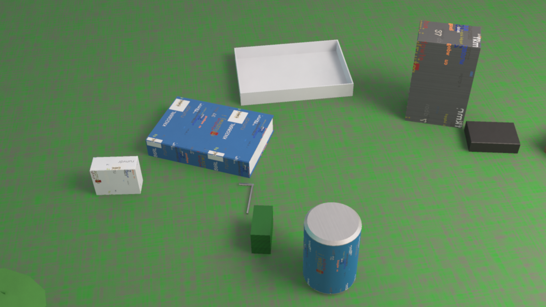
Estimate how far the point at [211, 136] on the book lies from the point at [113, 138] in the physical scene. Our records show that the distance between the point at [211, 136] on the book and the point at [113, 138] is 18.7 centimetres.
18.7 centimetres.
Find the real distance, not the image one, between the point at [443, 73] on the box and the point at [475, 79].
~20.5 centimetres.
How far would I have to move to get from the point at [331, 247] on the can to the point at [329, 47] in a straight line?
~60.8 centimetres.
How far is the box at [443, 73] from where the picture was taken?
~107.2 centimetres.
